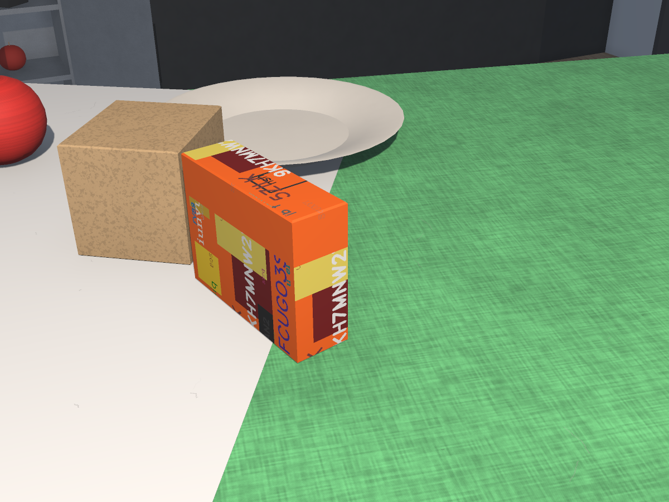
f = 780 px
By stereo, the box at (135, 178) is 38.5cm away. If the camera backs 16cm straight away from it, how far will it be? 54.5cm
